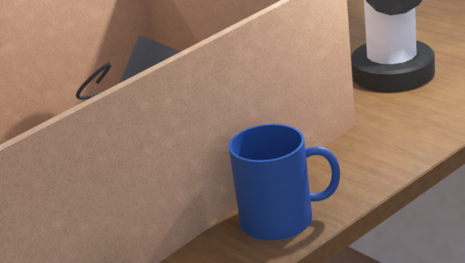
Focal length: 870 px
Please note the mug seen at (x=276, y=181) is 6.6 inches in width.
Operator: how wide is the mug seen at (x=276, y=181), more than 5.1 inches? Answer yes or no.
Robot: Yes.
